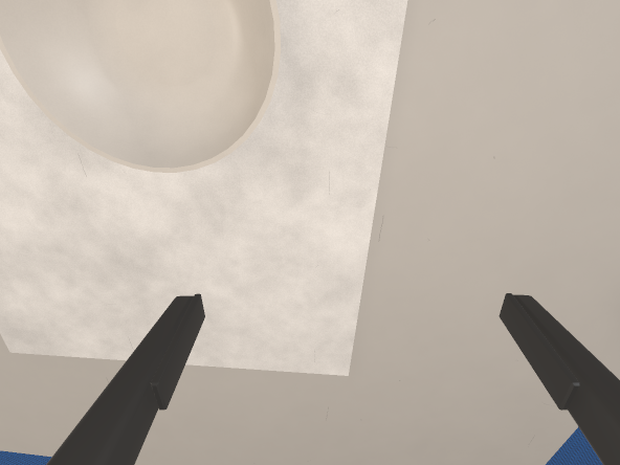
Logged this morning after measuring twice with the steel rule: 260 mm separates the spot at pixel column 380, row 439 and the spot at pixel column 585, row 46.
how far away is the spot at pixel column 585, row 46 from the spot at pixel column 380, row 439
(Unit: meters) 0.26m
